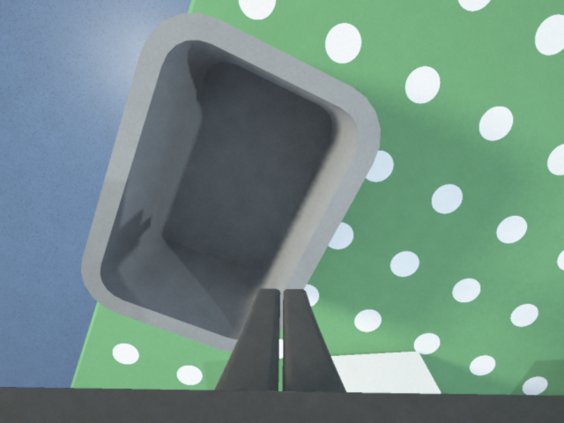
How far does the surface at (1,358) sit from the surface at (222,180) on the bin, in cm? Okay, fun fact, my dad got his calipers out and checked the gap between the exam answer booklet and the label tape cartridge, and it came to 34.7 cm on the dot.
In the real scene, the surface at (222,180) on the bin and the surface at (1,358) are separated by 146.6 cm, point to point.

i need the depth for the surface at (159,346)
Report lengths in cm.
The surface at (159,346) has a depth from the camera of 17.5 cm.

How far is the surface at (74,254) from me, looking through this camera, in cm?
Along the camera's viewing axis, the surface at (74,254) is 98.8 cm out.

